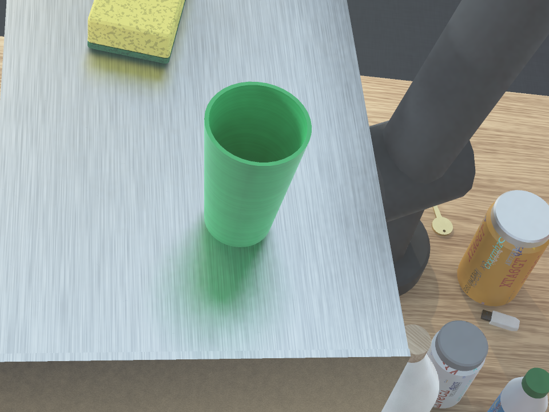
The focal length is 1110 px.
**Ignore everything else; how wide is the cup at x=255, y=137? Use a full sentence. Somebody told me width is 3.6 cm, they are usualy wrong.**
The cup at x=255, y=137 has a width of 6.6 cm.

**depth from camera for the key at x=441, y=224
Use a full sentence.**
The key at x=441, y=224 has a depth from the camera of 144.2 cm.

